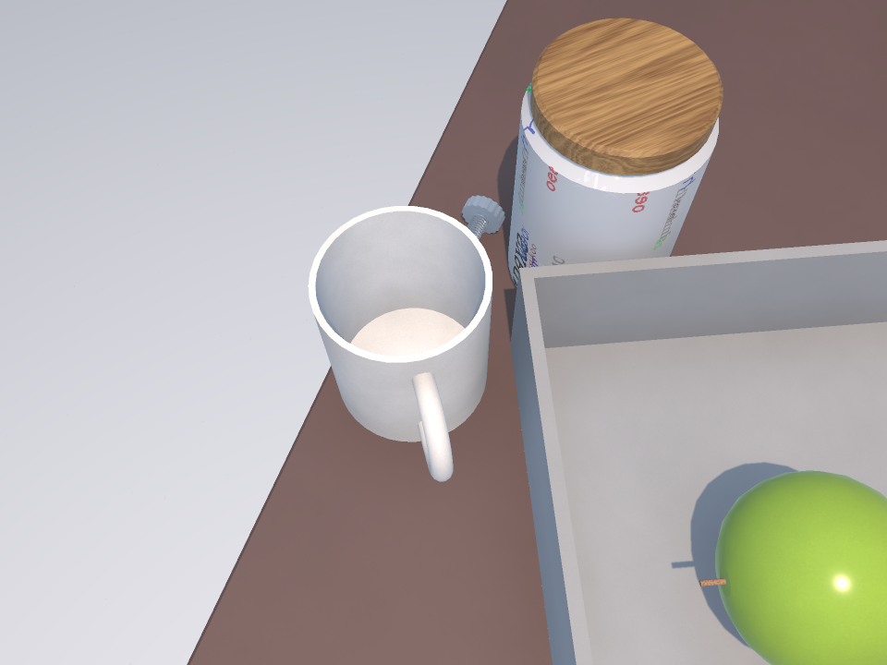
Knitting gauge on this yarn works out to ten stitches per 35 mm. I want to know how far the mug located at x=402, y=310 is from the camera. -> 434 mm
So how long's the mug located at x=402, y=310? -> 116 mm
